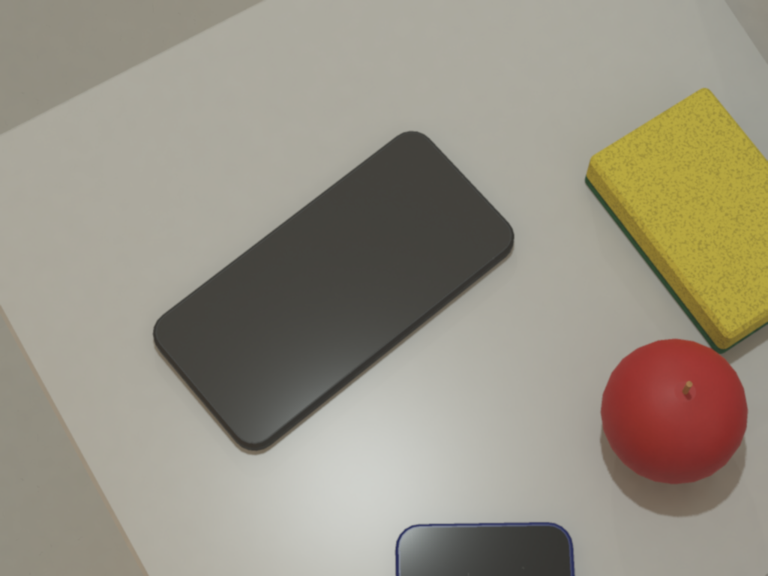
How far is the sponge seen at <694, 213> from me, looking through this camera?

77.7 cm.

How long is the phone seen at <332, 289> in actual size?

15.9 cm.

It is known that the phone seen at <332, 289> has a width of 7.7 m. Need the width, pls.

That 7.7 m doesn't fit this picture. I'd estimate 7.7 cm.

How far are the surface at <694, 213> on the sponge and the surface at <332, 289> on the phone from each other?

16.5 cm.

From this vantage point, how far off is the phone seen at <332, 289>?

78 cm.

